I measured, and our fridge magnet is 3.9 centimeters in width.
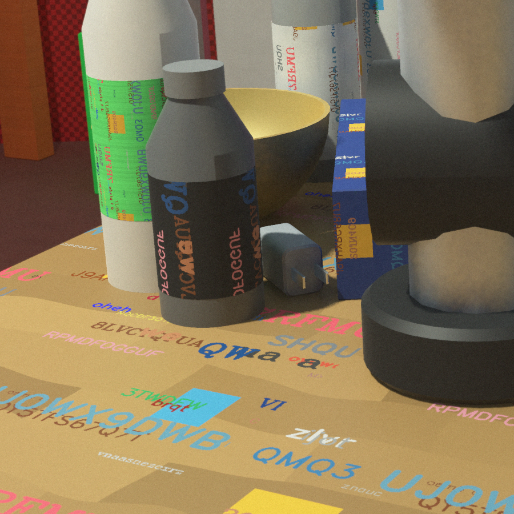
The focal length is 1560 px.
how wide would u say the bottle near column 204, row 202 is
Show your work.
Depth: about 76.9 cm
Opposite edges: (150, 197), (256, 189)
Span in the image = sqrt((256 - 150)^2 + (197 - 189)^2) = 106 px
Actual span = depth * span in the image / focal length = 76.9 * 106 / 1560 = 5.2 cm
